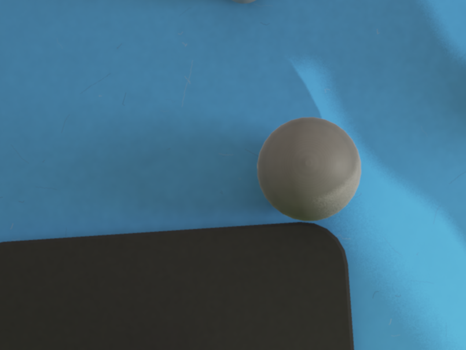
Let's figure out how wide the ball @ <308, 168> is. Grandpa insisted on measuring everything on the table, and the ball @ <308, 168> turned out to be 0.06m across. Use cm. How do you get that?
True span ≈ 6.0 cm, as given
Answer: 6.0 cm
